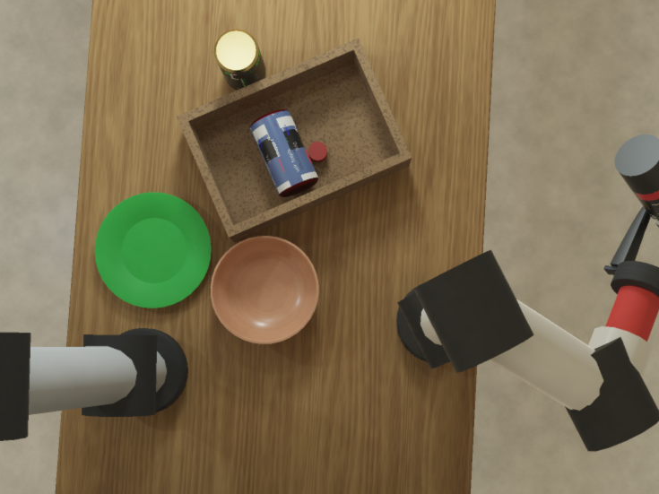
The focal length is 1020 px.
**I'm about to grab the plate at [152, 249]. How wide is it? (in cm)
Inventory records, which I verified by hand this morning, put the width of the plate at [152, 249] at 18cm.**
According to the information above, 18cm.

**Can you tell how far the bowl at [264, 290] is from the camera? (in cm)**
It's 161cm away.

